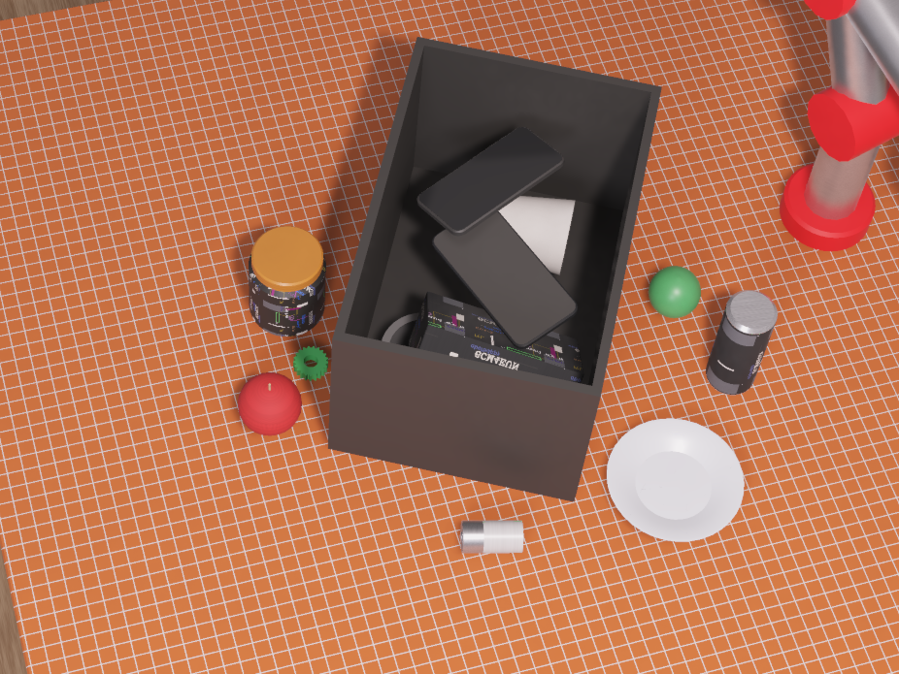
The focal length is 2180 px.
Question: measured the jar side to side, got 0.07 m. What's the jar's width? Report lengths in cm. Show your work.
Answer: True size ≈ 7.0 cm, as given
There's nothing to calculate: the width is 7.0 cm.
